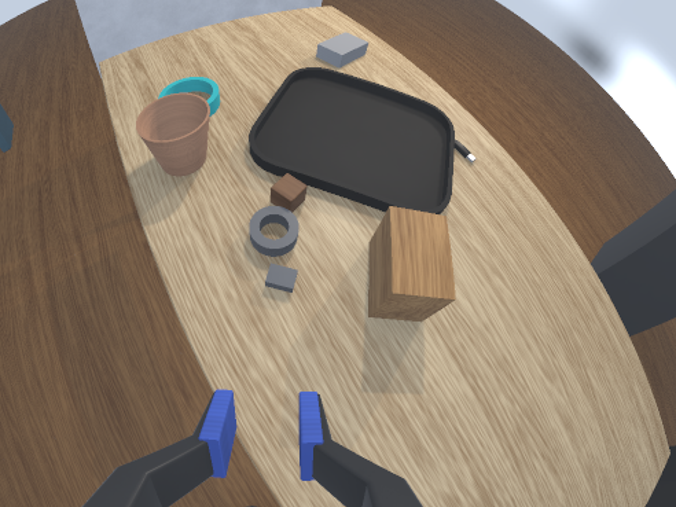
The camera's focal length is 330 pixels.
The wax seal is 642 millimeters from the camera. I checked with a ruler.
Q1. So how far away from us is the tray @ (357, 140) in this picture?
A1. 455 millimeters

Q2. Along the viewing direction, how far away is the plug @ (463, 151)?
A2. 485 millimeters

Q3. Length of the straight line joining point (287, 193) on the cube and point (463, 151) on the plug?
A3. 299 millimeters

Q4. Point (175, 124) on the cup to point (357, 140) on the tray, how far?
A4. 252 millimeters

